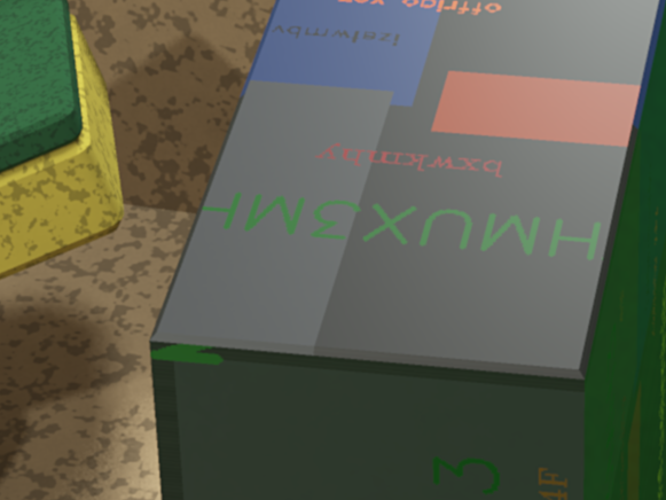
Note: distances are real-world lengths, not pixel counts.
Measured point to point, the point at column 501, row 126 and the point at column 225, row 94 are 28.7cm apart.
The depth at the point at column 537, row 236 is 47cm.
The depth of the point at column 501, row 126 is 49.1cm.
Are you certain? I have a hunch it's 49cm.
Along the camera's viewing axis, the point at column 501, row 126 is 49.1cm out.
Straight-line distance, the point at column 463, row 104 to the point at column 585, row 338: 5.3cm.
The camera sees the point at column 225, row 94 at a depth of 77.3cm.
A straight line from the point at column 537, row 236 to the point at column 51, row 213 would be 19.2cm long.
